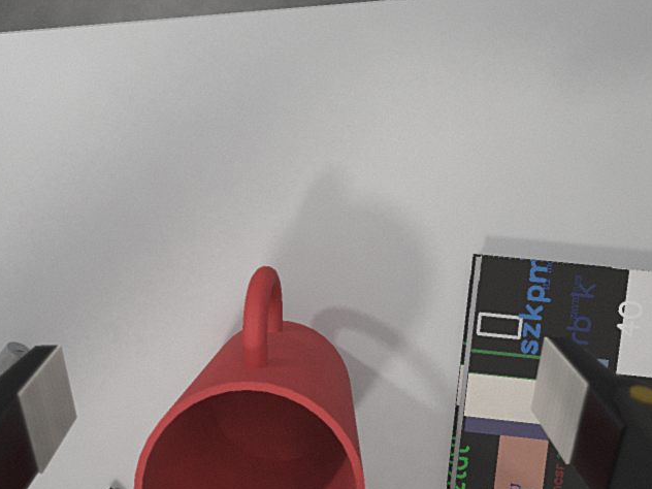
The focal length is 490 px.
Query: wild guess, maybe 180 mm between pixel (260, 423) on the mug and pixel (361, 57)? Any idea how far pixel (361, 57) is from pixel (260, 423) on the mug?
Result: Close to 217 mm.
